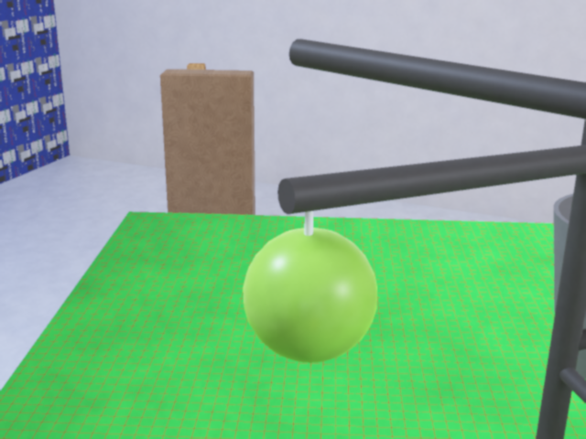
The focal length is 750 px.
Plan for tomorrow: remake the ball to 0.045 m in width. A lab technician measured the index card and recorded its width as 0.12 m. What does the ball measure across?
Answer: 0.041 m
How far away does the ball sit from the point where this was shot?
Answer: 0.22 m
